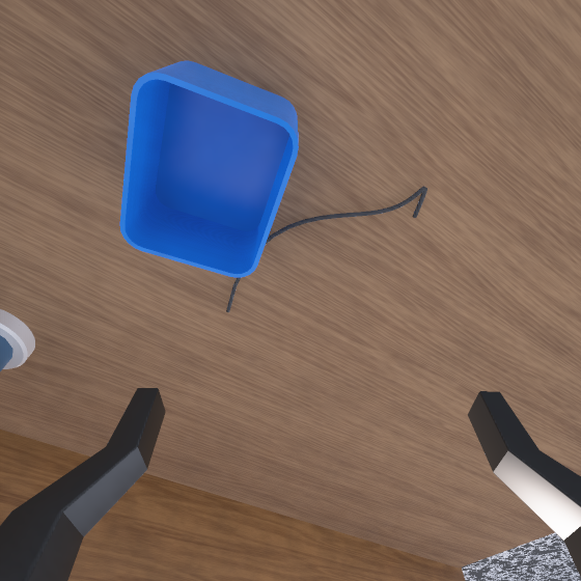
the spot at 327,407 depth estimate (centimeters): 52.3
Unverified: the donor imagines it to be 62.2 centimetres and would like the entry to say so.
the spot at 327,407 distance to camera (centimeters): 52.3
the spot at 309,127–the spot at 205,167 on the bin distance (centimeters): 9.5
